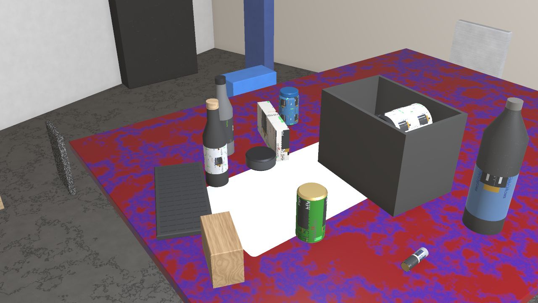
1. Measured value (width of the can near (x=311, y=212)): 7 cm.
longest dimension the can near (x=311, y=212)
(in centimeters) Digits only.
15
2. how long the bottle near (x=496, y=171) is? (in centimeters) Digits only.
35
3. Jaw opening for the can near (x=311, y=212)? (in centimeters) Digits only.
7
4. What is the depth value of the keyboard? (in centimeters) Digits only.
131
